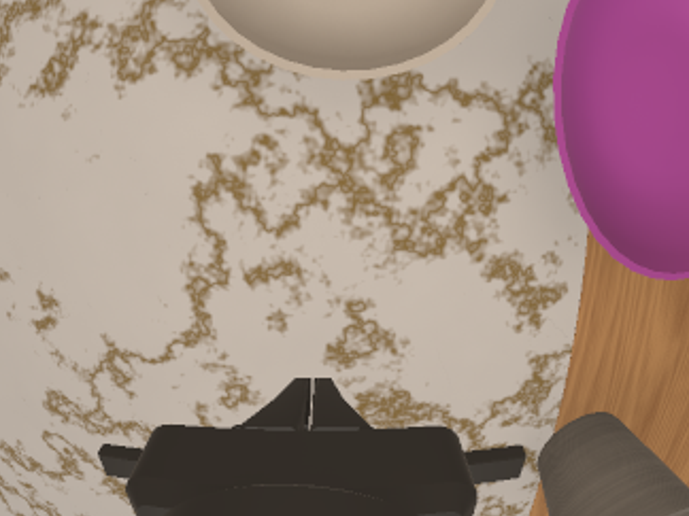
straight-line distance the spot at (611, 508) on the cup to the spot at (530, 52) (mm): 189
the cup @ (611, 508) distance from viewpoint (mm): 146
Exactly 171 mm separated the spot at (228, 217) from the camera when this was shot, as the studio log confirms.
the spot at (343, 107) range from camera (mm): 156
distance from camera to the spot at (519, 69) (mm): 151
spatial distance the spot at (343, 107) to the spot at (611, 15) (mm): 114
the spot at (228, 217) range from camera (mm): 171
